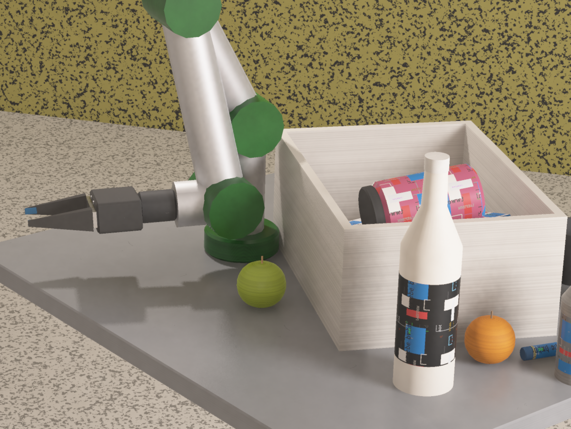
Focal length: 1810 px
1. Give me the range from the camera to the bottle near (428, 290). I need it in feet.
7
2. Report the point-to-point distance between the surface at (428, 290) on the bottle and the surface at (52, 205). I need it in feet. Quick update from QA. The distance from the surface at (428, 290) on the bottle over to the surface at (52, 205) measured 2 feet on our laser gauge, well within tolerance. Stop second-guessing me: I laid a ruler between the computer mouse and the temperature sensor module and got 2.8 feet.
2
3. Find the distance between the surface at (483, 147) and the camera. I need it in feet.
8
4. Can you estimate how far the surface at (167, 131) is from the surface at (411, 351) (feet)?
10
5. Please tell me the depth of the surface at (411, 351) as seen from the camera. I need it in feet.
7
